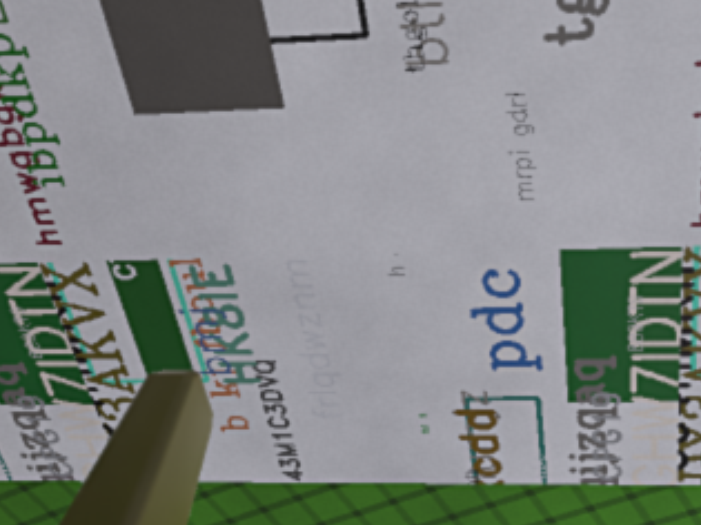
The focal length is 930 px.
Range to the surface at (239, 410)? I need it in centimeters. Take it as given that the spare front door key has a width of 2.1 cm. 23.8 cm.
